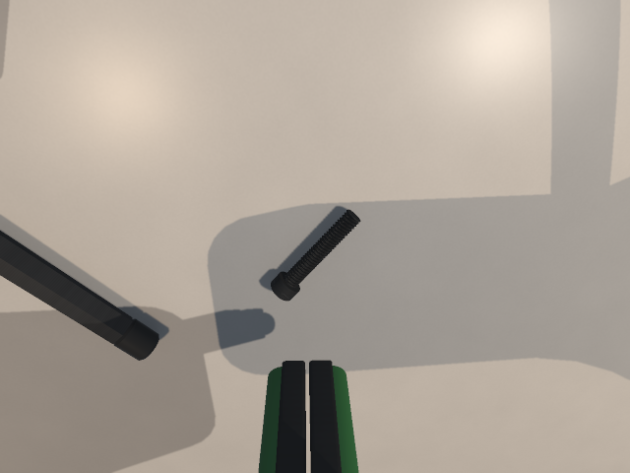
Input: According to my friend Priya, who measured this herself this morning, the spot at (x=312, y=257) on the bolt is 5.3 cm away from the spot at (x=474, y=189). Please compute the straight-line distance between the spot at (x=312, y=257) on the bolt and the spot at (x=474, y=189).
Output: 5.3 cm.
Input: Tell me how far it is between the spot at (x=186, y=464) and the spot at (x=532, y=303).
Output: 15.4 cm.
